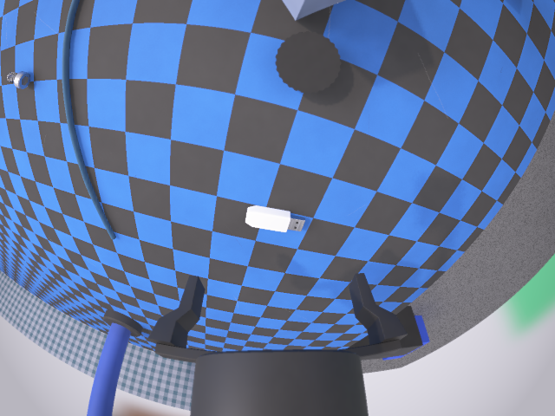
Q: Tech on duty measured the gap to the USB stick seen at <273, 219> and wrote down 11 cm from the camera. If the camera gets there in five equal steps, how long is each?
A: 2.2 cm
